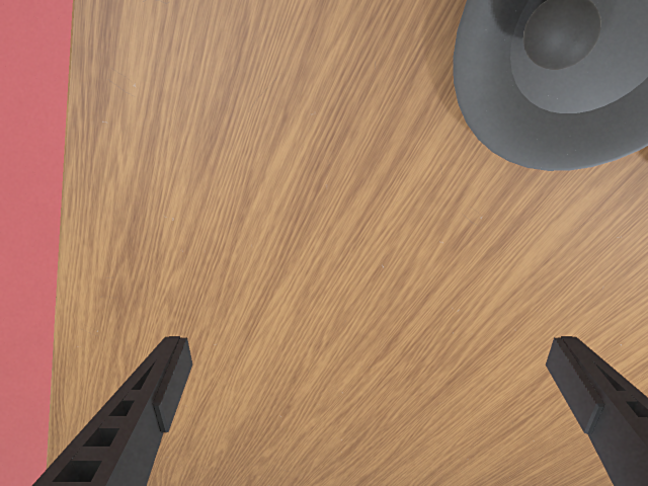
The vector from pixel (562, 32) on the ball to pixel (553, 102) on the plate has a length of 77 mm.
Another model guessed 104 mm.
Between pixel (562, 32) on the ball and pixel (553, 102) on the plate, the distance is 77 mm.
